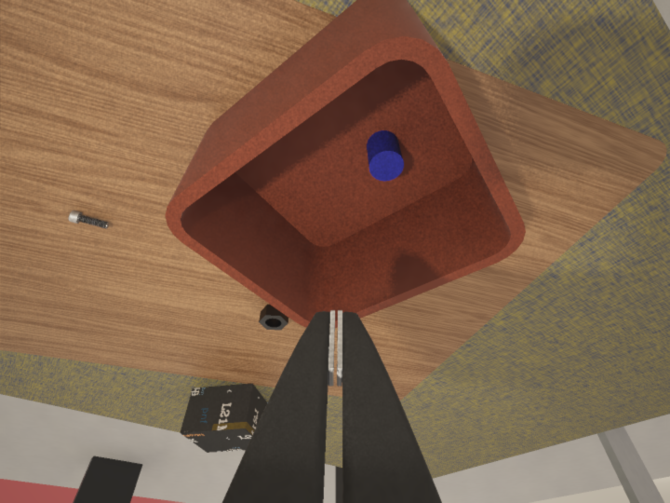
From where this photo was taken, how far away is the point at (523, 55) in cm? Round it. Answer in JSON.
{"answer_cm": 20}
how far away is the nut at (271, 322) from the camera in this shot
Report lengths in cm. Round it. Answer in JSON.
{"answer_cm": 37}
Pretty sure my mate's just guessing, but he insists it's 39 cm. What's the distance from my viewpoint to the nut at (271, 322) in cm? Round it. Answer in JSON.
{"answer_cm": 37}
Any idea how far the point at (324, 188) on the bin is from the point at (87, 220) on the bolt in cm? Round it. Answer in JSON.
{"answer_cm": 18}
